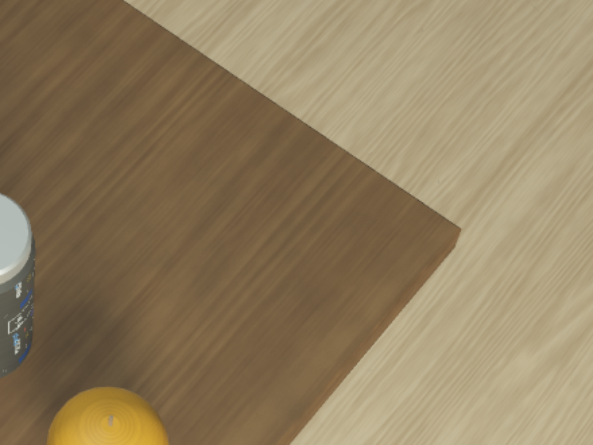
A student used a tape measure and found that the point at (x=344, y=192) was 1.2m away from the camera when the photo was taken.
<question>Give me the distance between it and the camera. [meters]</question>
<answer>That's given as 1.2m.</answer>
